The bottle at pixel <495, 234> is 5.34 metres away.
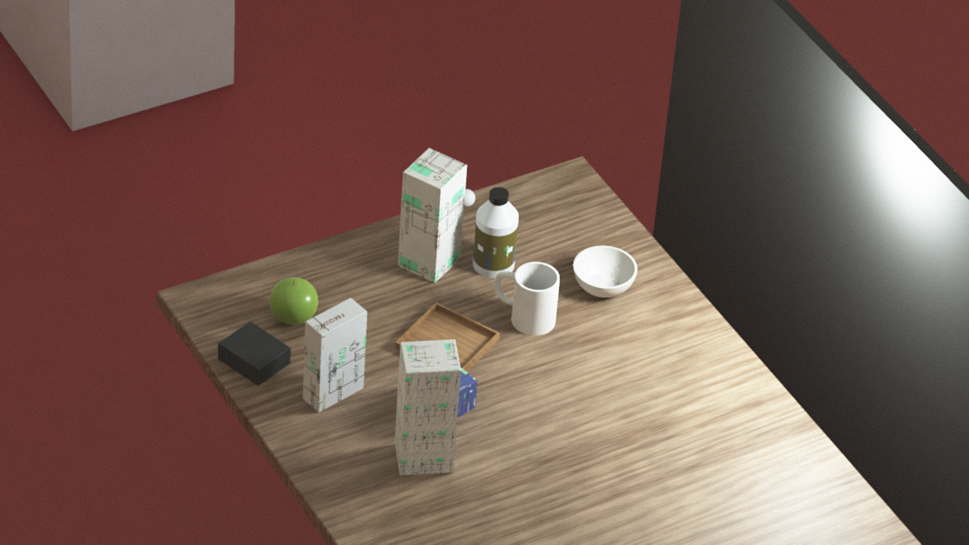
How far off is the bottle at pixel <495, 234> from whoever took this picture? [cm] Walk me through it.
Distance from the camera = 534.0 cm (given)
Answer: 534.0 cm
